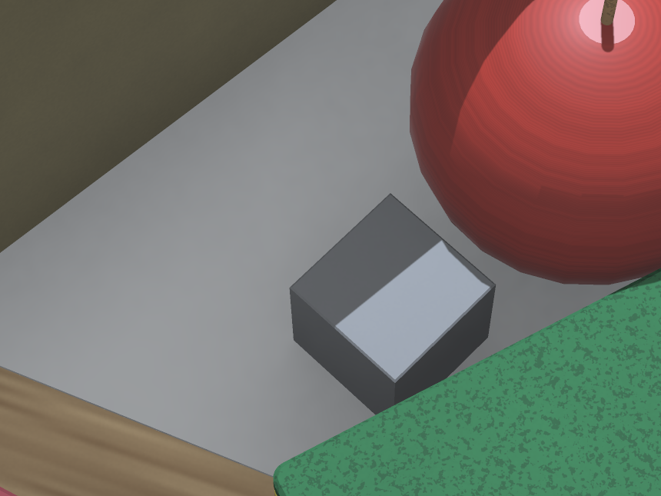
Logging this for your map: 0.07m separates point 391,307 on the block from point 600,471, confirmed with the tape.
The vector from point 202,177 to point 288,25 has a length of 0.05m.
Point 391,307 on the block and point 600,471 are 0.07m apart.
